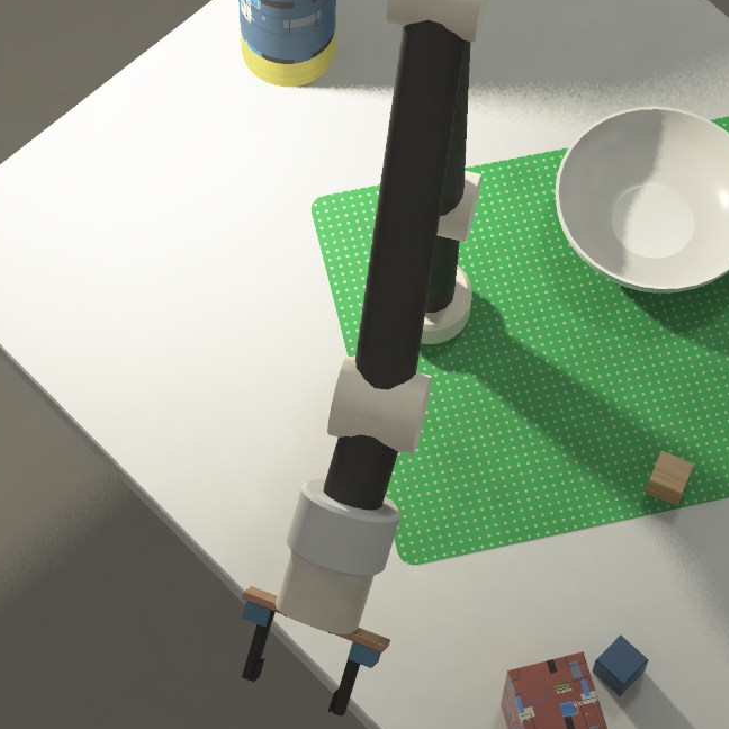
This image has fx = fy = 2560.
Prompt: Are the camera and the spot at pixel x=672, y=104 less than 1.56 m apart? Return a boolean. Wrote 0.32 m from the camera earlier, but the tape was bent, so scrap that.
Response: false

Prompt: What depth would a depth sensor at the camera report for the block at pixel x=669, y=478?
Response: 2.17 m

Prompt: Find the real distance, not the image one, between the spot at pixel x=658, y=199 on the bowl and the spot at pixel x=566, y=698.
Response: 0.51 m

